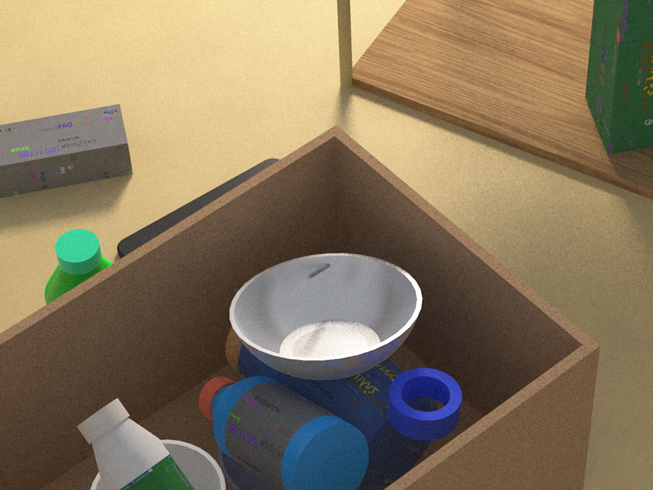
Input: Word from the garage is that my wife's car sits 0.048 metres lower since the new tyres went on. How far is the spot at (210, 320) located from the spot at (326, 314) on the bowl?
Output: 0.1 metres
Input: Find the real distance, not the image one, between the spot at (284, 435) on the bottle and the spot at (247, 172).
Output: 0.37 metres
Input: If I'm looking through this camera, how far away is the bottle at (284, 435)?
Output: 1.23 metres
